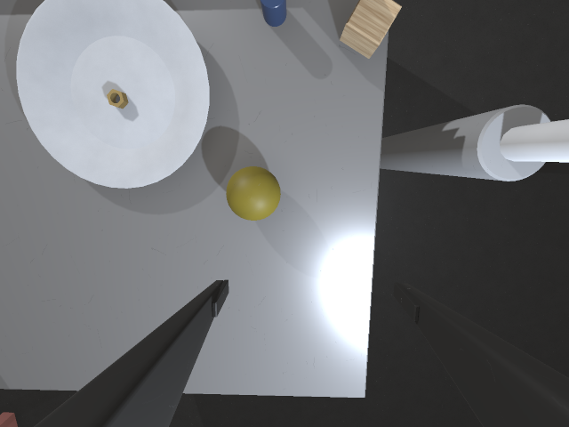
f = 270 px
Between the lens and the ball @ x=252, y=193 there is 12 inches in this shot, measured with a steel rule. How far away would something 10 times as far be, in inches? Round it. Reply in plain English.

It works out to 120 inches.

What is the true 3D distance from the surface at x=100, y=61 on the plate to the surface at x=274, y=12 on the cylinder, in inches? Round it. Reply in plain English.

9 inches

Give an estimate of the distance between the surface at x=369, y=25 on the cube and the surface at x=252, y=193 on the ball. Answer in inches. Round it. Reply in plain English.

I get 9 inches.

